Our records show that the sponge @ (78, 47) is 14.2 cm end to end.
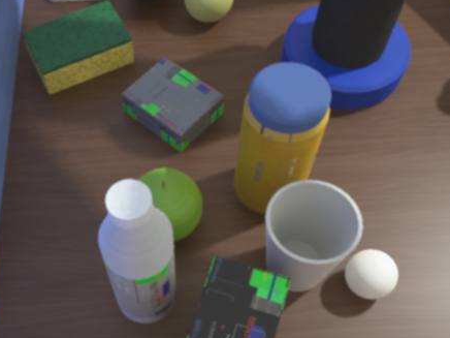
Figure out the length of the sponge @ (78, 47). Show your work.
True span ≈ 14.2 cm, as given
There's nothing to calculate: the length is 14.2 cm.
